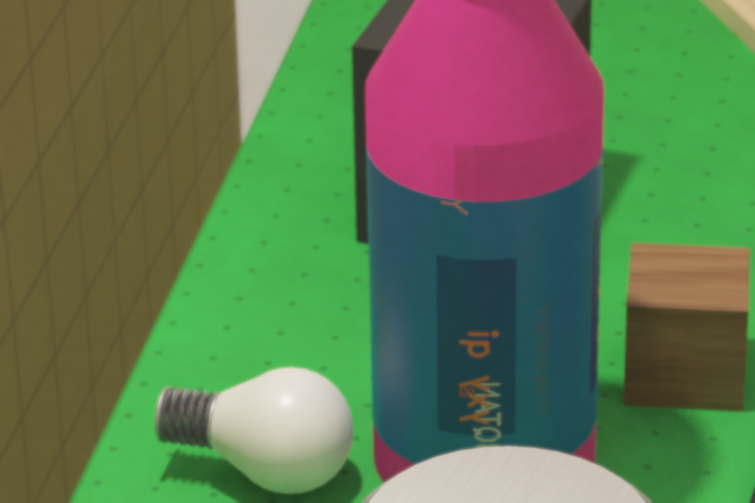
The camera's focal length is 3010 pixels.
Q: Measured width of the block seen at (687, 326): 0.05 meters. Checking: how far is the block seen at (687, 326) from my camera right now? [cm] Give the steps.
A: Real span: about 5.0 cm (your figure)
Endpoints: (625, 324), (747, 329)
Span in pixels = sqrt((747 - 625)^2 + (329 - 324)^2) = 122 px
Depth = focal length * real span / span in pixels = 3010 * 5.0 / 122 = 123.4 cm
